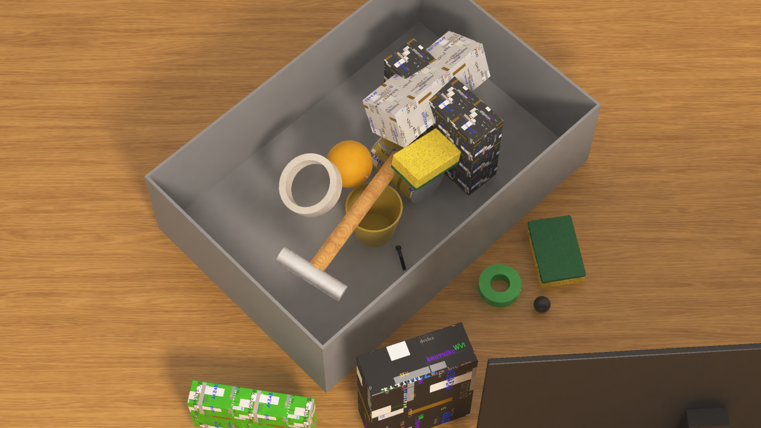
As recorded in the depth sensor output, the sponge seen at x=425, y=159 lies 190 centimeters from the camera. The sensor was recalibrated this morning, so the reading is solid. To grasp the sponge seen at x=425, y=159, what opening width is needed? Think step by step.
Distance from the camera: about 190.0 cm, as given
Opposite edges: (414, 141), (437, 177)
Size in the image = sqrt((437 - 414)^2 + (177 - 141)^2) = 43 px
Focal length: about 1470 px
True size = distance from the camera * size in the image / focal length = 190.0 * 43 / 1470 = 5.6 cm
